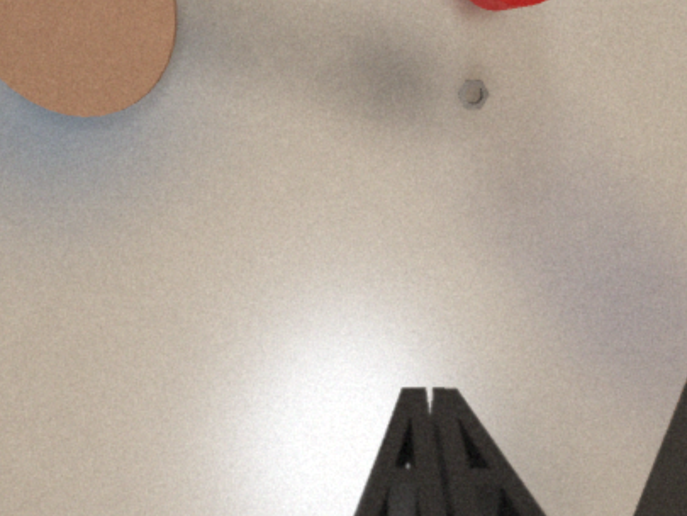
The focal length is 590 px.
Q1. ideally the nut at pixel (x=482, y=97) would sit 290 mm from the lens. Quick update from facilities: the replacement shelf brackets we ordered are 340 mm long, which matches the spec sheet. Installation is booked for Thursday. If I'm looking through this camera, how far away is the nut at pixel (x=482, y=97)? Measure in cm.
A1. About 28.7 centimetres.

